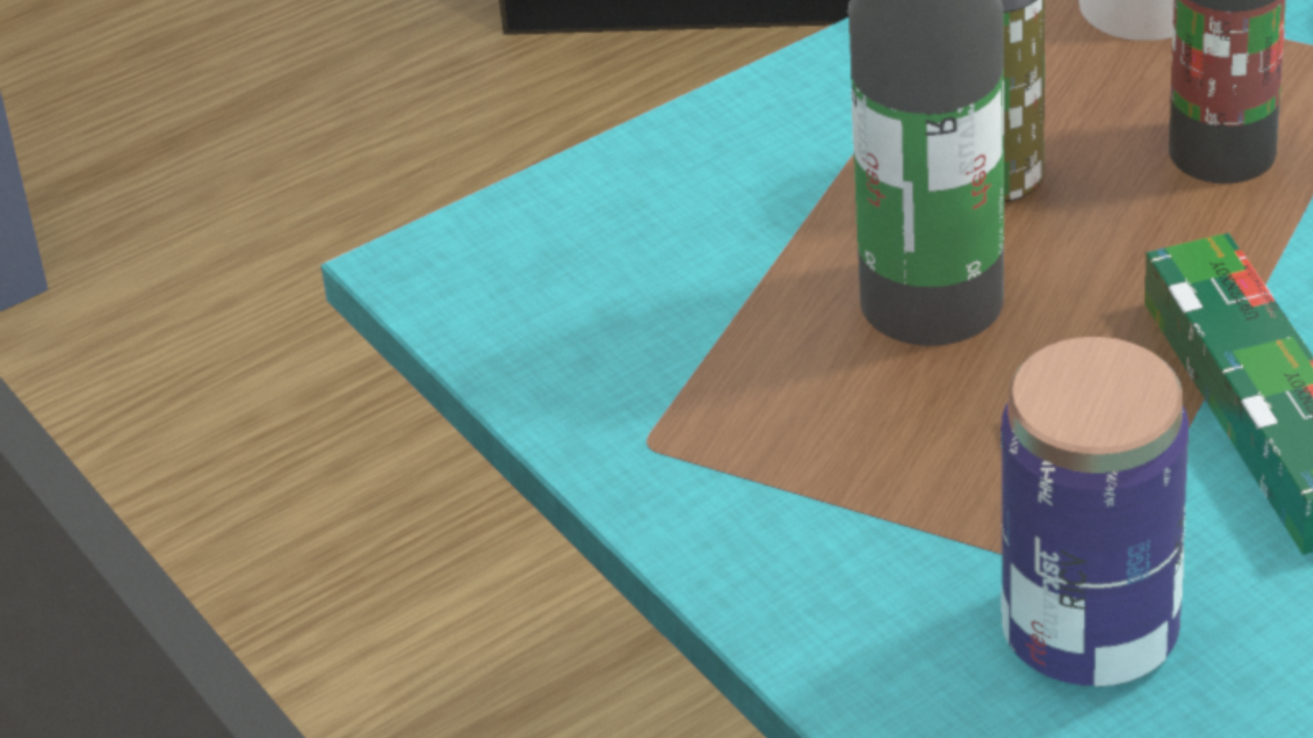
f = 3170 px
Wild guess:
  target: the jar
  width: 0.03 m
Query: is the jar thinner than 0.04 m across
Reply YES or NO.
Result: NO
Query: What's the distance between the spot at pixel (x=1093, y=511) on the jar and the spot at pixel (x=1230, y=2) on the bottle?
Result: about 0.38 m
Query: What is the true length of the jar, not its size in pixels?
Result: about 0.16 m
